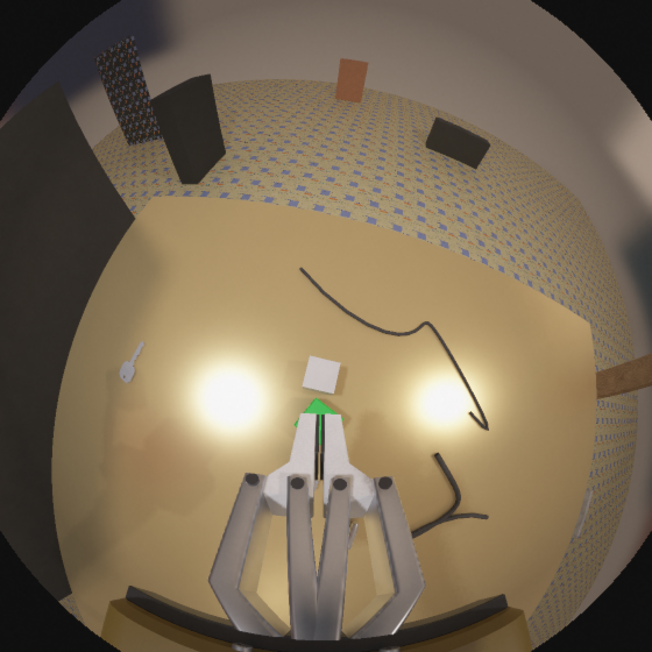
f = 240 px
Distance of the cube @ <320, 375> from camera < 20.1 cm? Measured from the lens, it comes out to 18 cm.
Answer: yes
